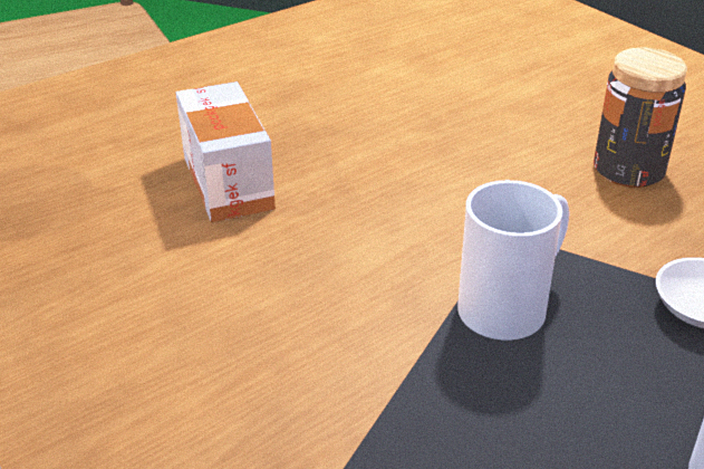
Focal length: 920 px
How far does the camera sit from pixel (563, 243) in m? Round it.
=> 0.83 m.
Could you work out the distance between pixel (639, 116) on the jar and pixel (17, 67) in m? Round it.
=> 1.4 m.
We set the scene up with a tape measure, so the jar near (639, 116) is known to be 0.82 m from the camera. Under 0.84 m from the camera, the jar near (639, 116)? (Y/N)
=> Y.
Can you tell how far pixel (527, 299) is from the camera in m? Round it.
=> 0.68 m.
